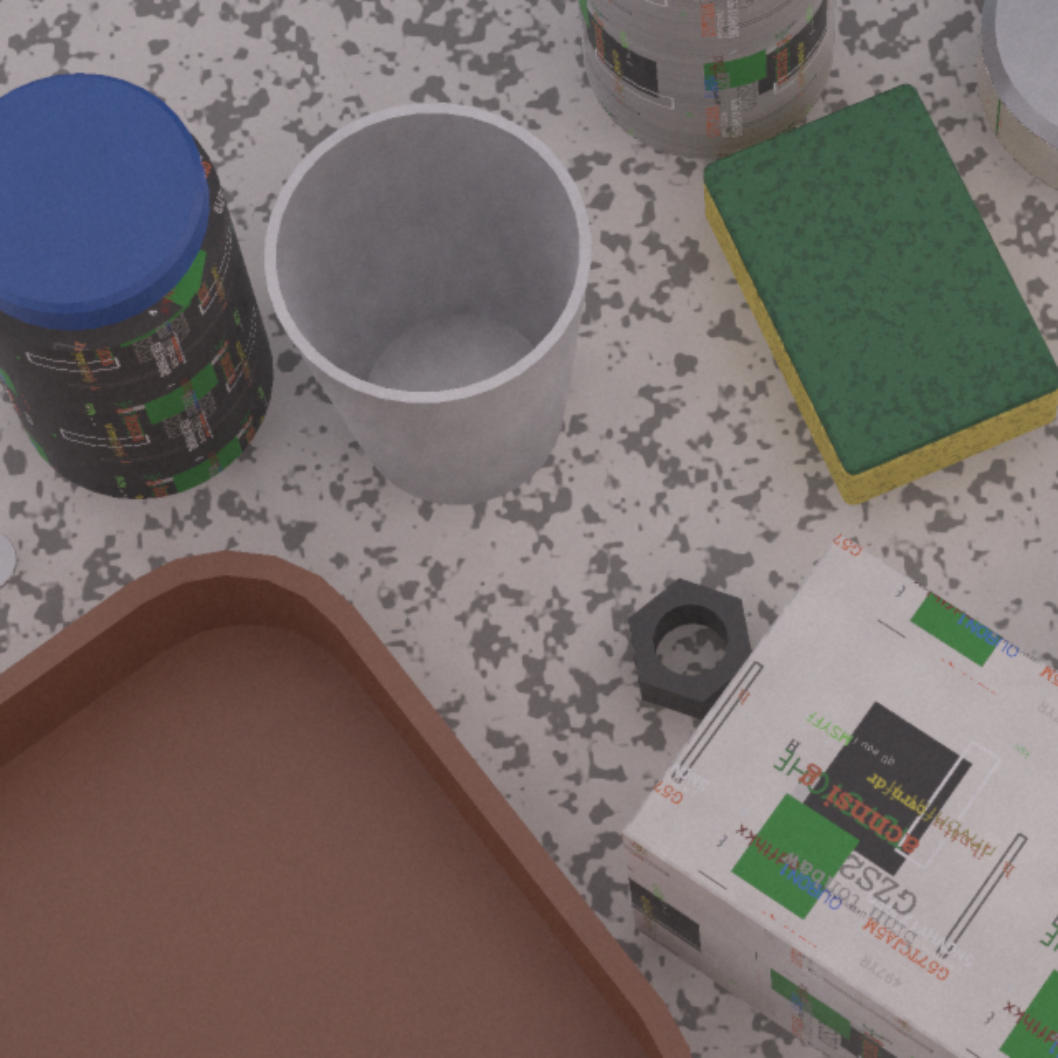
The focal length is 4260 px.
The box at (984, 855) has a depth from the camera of 1074 mm.
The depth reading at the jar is 1091 mm.
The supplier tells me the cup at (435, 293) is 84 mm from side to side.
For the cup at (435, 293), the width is 84 mm.
